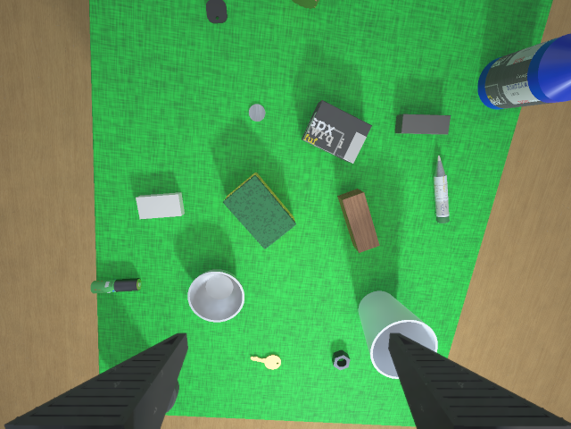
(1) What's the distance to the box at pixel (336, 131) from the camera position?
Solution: Approximately 386 mm
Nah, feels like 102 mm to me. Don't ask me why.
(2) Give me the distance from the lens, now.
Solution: Approximately 386 mm
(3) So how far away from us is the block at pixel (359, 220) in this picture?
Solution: Approximately 421 mm
